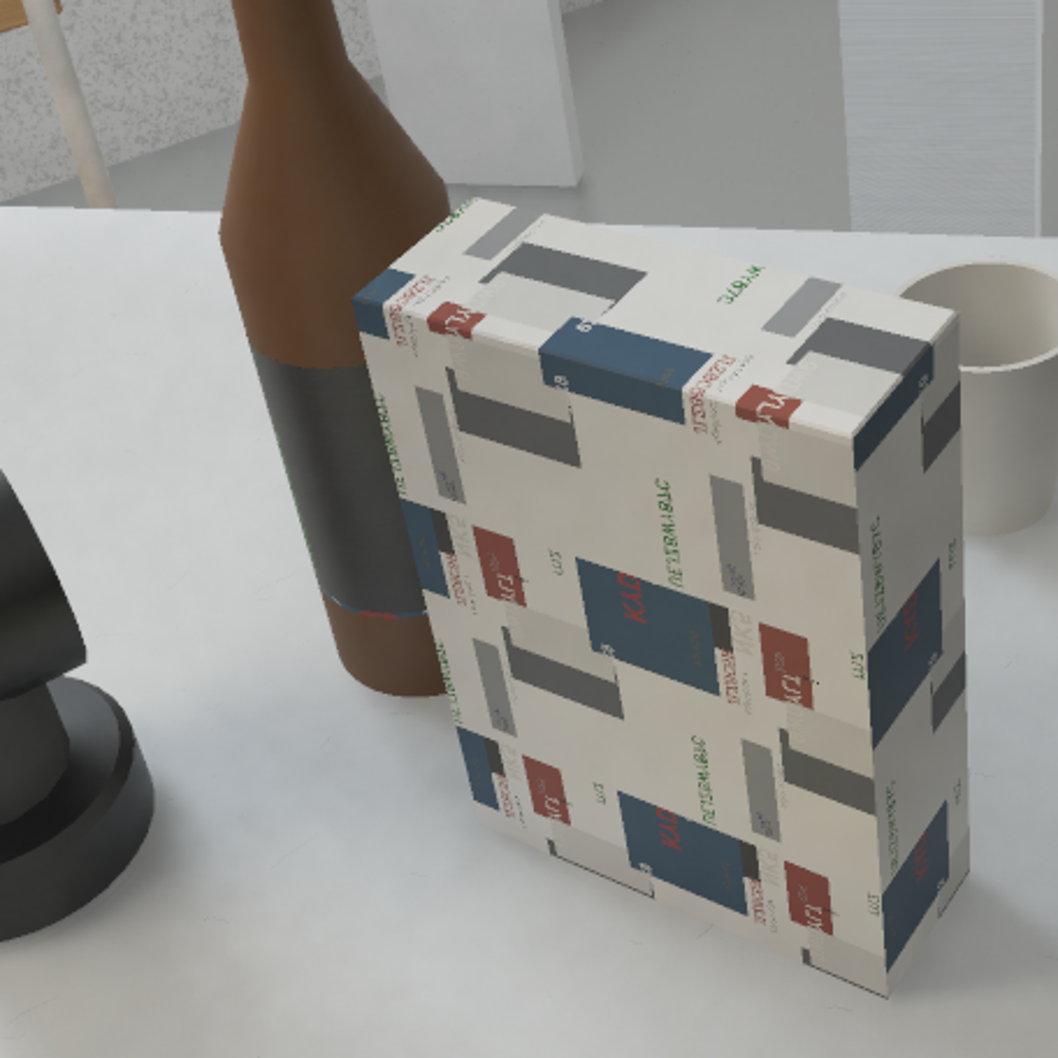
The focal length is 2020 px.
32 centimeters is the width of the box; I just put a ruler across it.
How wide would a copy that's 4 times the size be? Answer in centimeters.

128

